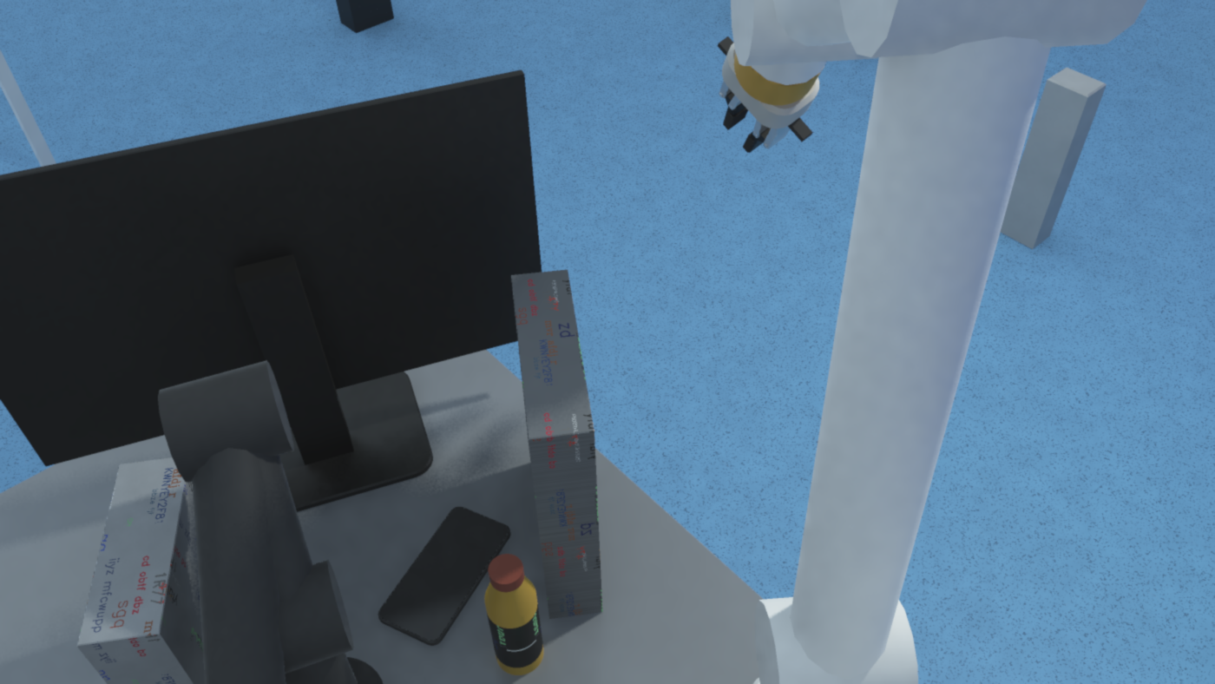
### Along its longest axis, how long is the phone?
approx. 14.6 cm

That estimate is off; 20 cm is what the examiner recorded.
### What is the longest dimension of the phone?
20 cm

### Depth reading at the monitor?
approx. 127.9 cm

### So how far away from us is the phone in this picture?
approx. 139.1 cm

